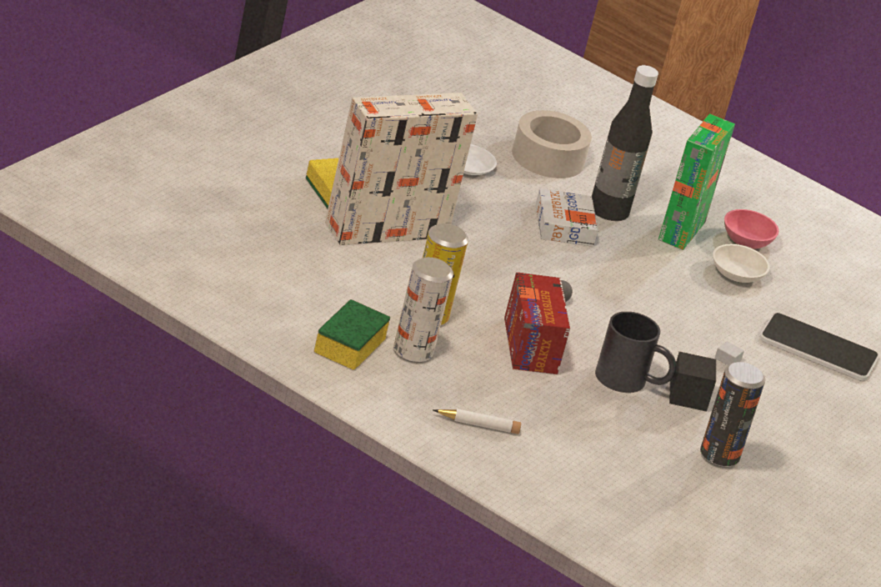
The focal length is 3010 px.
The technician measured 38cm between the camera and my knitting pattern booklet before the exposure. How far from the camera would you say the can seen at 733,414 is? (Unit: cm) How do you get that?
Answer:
True size ~ 5.3 cm
Endpoints: (712, 408), (752, 420)
Size in the image = sqrt((752 - 712)**2 + (420 - 408)**2) = 42 px
Depth = focal length * true size / size in the image = 3010 * 5.3 / 42 = 379.8 cm
